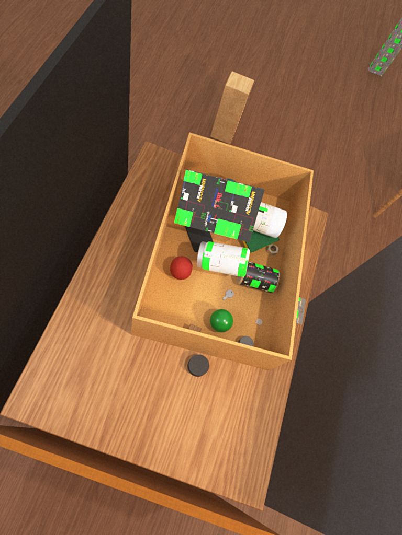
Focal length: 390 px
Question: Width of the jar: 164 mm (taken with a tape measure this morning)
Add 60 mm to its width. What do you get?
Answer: 224 mm.

